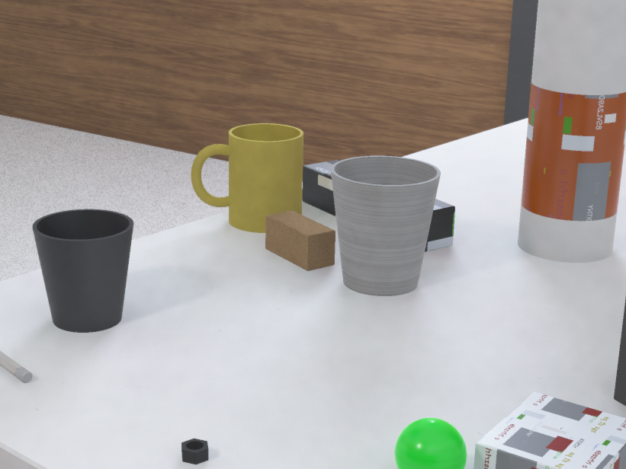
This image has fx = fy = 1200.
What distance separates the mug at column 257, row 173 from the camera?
Around 1134 mm.
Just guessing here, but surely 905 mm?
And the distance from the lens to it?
Around 1134 mm.
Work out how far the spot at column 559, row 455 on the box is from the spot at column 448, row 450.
Around 66 mm.
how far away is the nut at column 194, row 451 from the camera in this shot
Around 737 mm.
